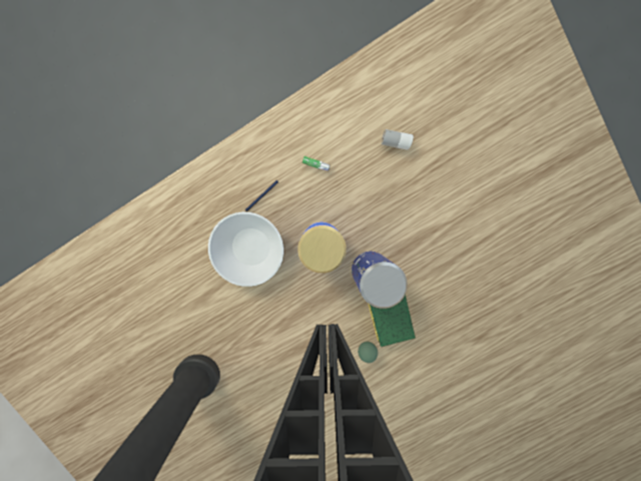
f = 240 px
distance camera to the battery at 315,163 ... 44.4 cm
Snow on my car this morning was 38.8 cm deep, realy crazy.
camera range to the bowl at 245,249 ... 47.3 cm
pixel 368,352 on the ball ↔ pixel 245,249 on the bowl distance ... 30.8 cm
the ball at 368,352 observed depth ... 46.6 cm
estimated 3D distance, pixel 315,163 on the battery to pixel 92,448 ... 77.2 cm
